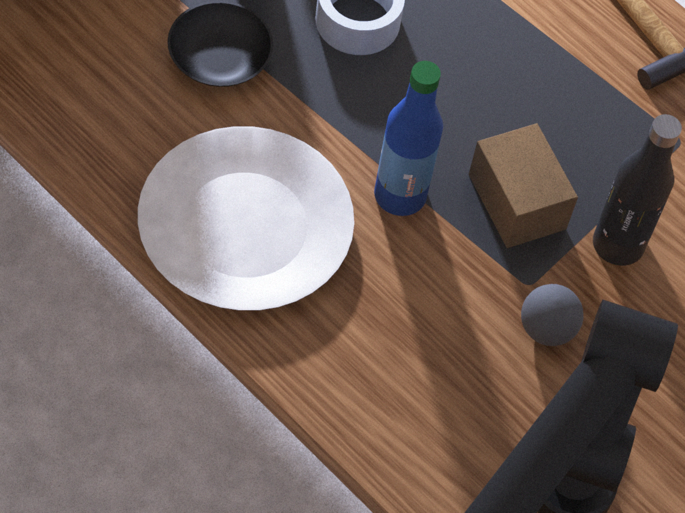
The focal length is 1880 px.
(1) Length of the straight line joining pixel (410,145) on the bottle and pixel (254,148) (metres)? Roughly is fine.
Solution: 0.2 m
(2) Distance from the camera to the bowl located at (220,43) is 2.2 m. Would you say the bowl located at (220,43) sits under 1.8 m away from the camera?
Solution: No
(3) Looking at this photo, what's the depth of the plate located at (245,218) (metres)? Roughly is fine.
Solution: 2.1 m
